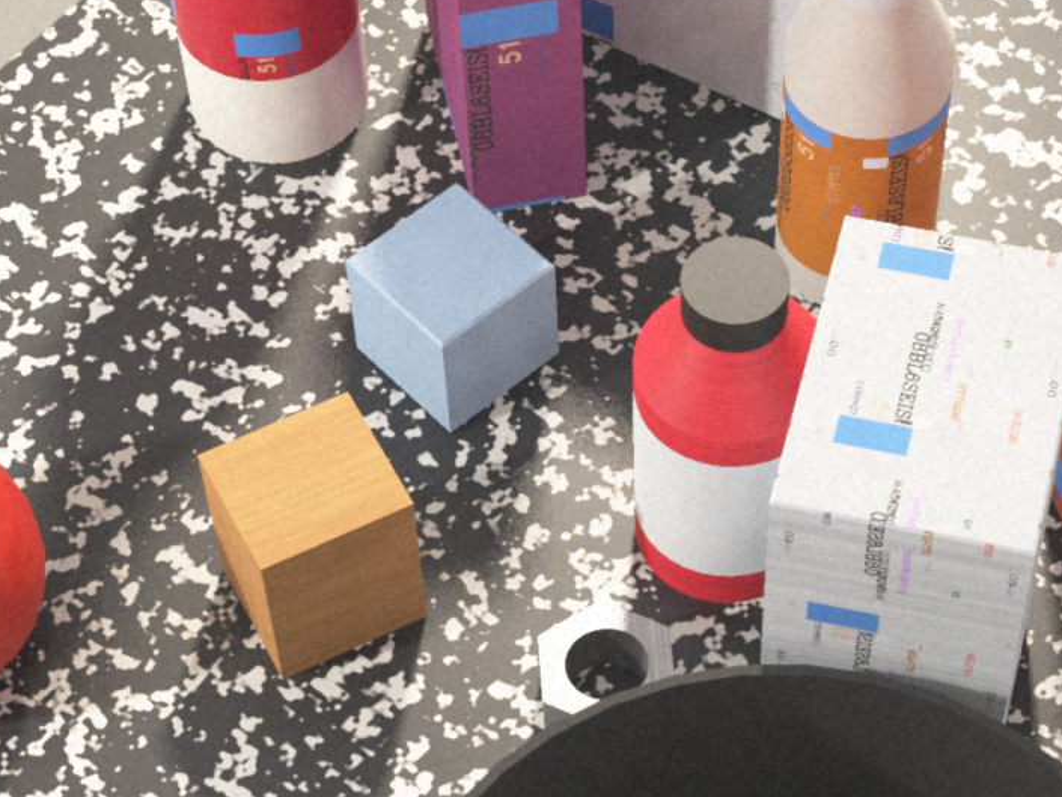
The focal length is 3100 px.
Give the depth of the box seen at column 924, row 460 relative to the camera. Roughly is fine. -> 29 in
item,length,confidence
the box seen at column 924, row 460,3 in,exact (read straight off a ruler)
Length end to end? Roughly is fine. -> 3 in
